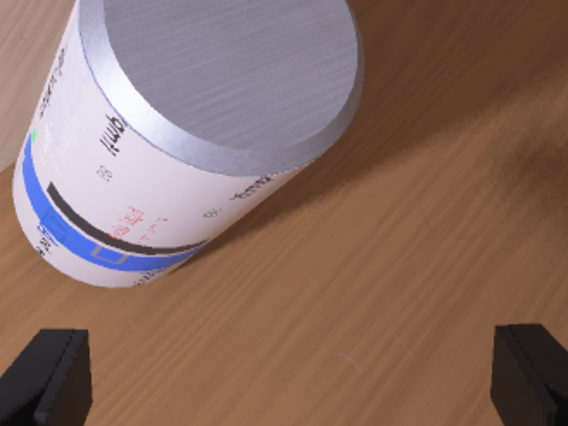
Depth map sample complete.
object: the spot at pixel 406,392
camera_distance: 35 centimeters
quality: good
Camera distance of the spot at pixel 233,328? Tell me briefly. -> The camera is 32.7 centimeters from the spot at pixel 233,328.
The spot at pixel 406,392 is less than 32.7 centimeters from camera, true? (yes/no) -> No
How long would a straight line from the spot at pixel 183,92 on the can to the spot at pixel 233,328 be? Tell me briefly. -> It comes to 15.6 centimeters.
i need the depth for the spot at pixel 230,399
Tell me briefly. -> That's 31.9 centimeters.
